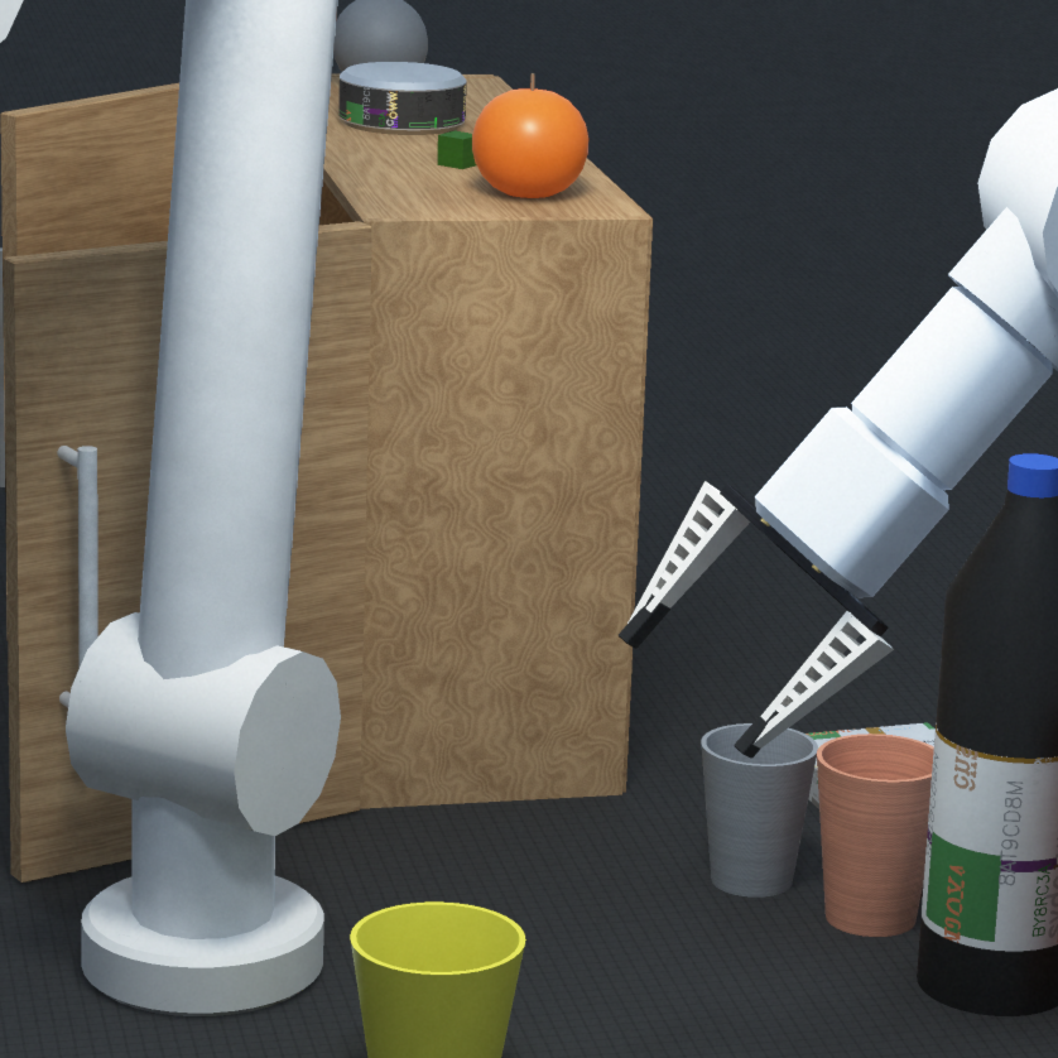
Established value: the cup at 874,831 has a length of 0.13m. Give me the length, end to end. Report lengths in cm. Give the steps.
Real size ≈ 13.0 cm (as stated)
There's nothing to calculate: the length is 13.0 cm.
